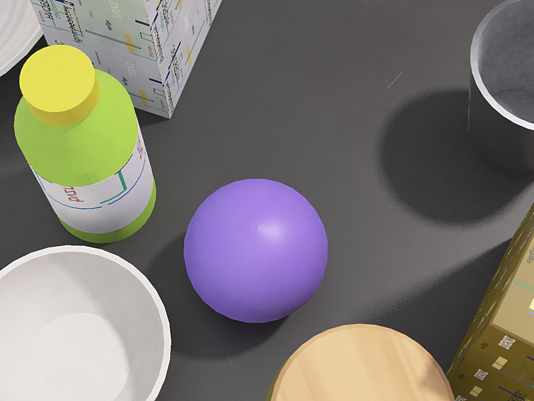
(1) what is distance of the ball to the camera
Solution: 473 millimeters
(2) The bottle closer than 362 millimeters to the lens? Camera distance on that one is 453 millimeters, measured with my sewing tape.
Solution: no
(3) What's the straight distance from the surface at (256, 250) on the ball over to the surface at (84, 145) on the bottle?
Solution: 86 millimeters
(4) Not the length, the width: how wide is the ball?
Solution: 65 millimeters
